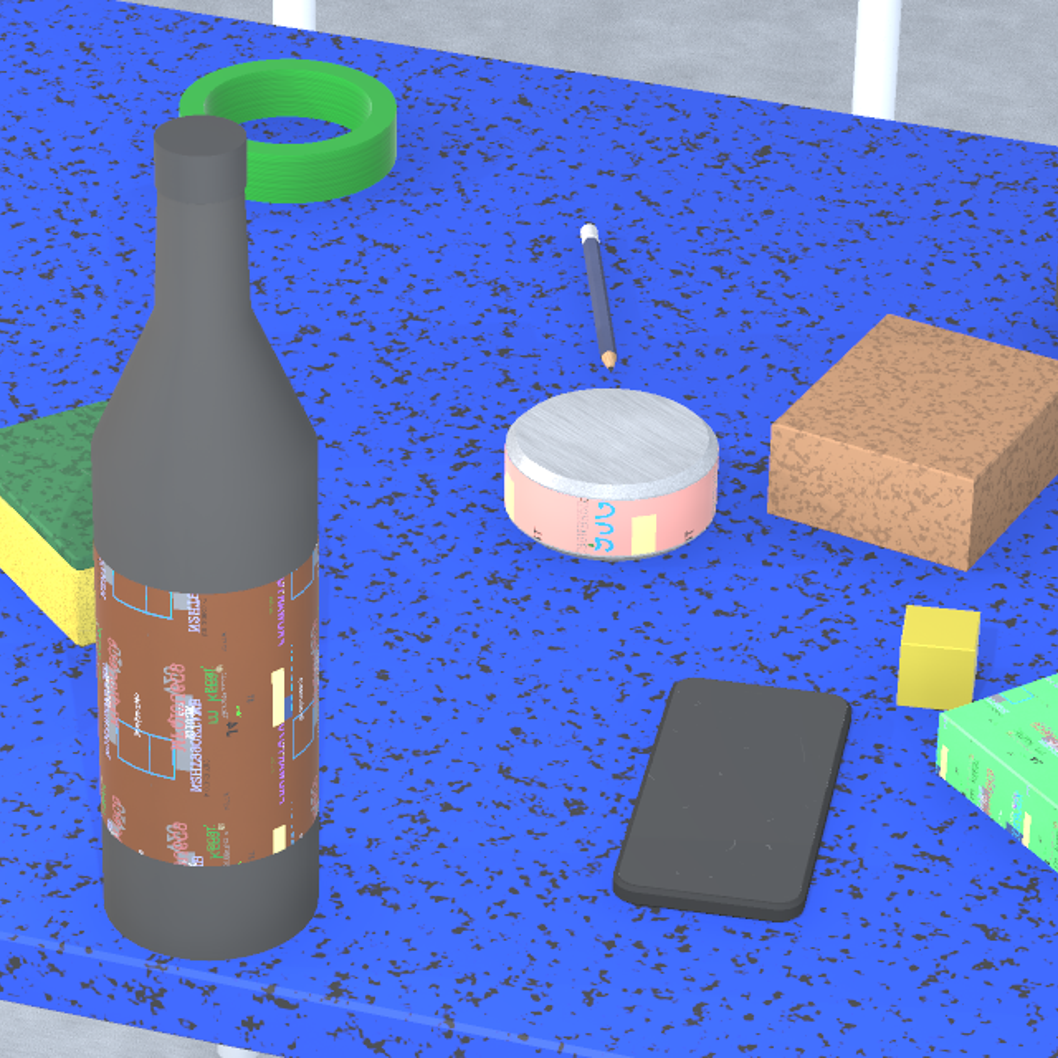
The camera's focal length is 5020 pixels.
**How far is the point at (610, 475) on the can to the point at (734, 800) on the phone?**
about 0.19 meters

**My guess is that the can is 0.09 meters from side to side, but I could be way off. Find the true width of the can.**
about 0.08 meters

